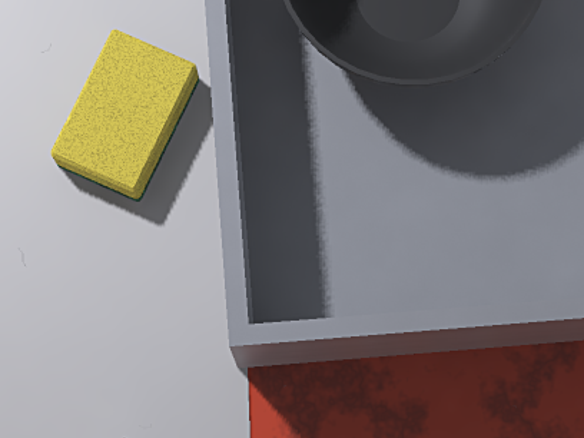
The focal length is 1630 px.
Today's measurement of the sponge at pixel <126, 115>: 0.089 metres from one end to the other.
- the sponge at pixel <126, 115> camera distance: 0.971 metres
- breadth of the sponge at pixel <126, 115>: 0.06 metres
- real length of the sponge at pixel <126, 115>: 0.089 metres
